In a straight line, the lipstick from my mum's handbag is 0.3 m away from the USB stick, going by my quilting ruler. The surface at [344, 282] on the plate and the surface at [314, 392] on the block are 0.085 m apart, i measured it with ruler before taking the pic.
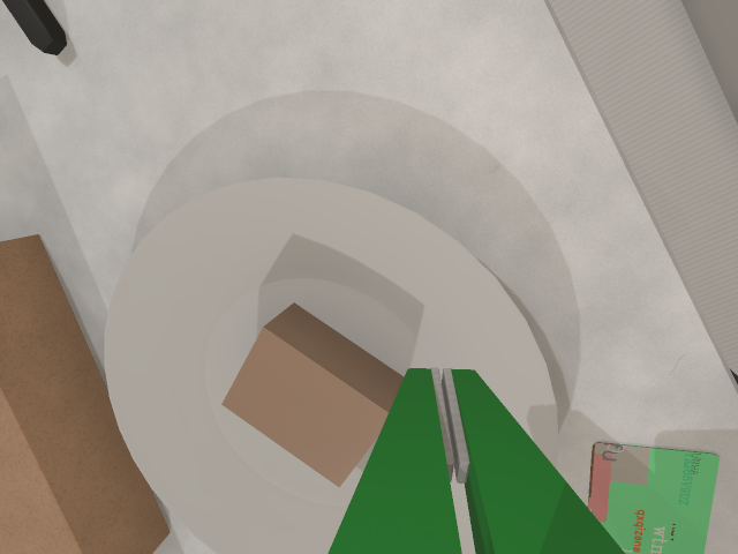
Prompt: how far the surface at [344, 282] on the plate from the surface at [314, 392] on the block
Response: Using the given value, 0.085 m.

